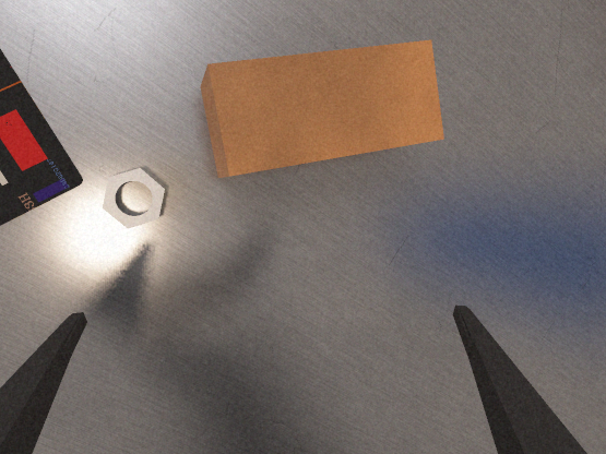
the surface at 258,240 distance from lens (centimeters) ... 25.5
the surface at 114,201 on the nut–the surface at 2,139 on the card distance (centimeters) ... 5.7
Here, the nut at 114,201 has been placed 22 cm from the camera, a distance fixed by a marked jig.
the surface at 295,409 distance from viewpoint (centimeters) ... 26.9
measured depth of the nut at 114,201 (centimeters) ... 22
